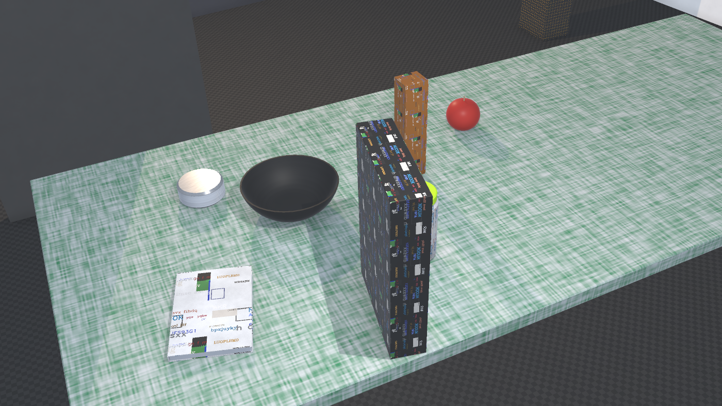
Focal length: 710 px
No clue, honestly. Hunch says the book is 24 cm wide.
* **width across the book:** 12 cm.
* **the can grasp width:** 8 cm.
